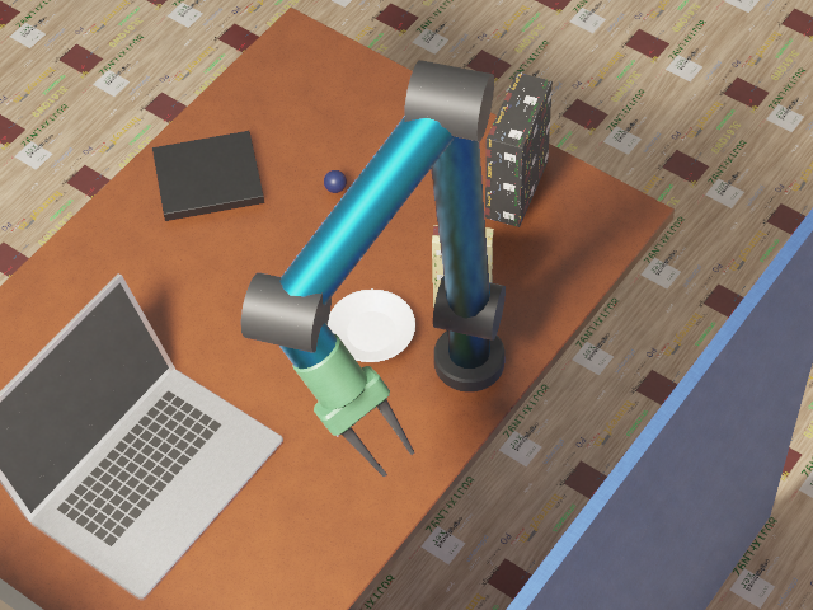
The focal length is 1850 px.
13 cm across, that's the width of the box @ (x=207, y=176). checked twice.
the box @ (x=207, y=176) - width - 13 cm.
